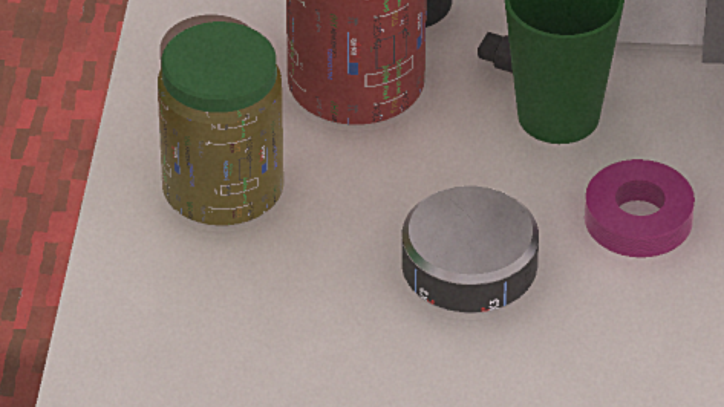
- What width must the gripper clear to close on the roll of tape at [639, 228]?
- About 7 cm.
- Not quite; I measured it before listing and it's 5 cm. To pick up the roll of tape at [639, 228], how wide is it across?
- 5 cm.
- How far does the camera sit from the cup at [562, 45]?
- About 188 cm.
